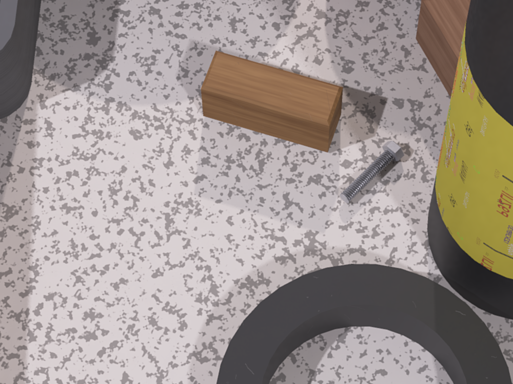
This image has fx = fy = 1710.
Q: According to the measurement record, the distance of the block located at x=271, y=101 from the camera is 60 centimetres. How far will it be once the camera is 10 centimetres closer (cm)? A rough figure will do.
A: 50 centimetres.
